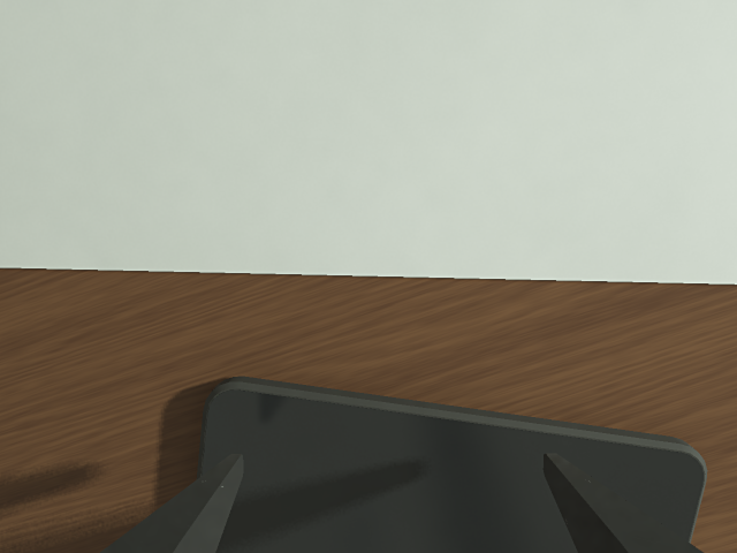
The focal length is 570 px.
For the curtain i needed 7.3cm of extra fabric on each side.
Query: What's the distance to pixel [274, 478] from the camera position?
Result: about 17.6cm
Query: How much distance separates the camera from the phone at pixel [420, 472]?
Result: about 17.5cm
